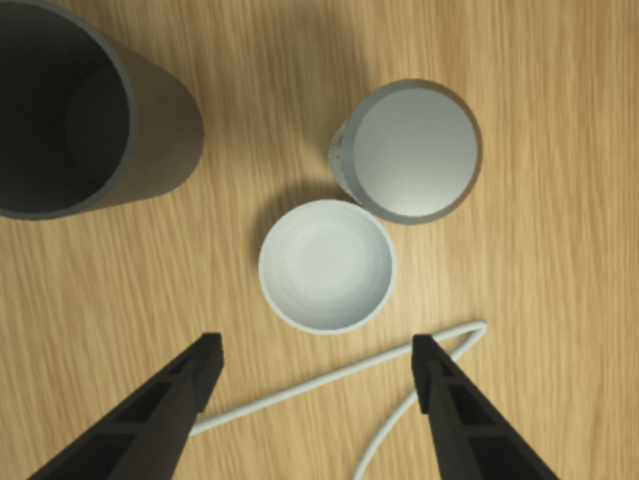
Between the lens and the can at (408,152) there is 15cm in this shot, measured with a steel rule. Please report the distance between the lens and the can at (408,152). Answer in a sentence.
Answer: Relative to the camera, the can at (408,152) sits at a depth of 15cm.
